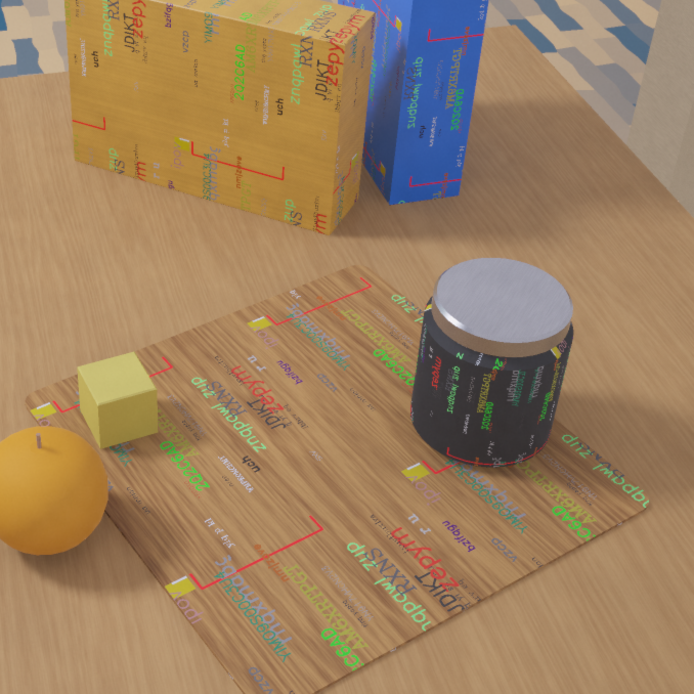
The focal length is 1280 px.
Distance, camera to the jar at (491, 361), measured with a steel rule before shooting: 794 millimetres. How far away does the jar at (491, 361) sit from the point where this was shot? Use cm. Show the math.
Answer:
Distance from the camera: about 79.4 cm (given)
So the depth is 79.4 cm.
